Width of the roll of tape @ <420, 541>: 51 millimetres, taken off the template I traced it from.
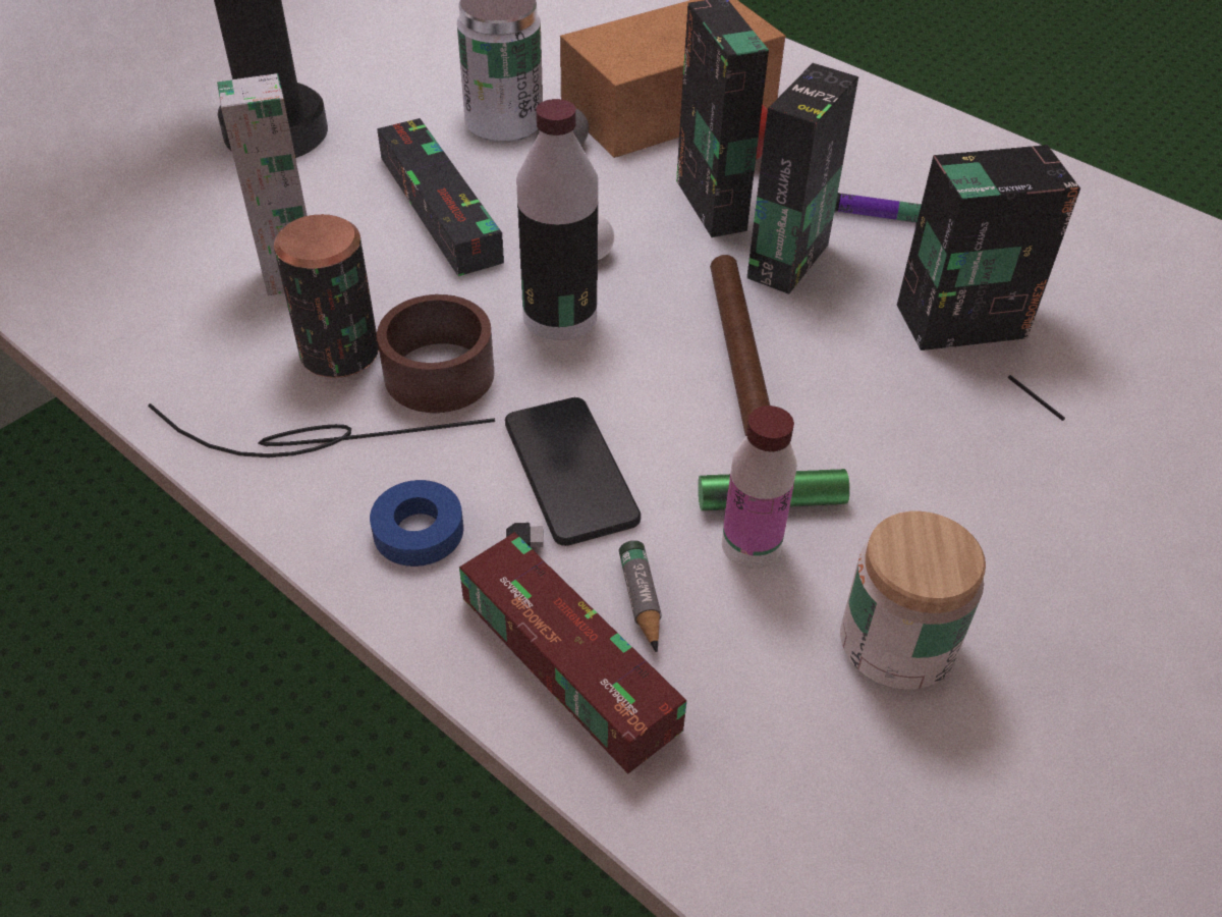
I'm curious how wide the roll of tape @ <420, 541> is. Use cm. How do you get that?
Real size ≈ 5.1 cm, as given
There's nothing to calculate: the width is 5.1 cm.
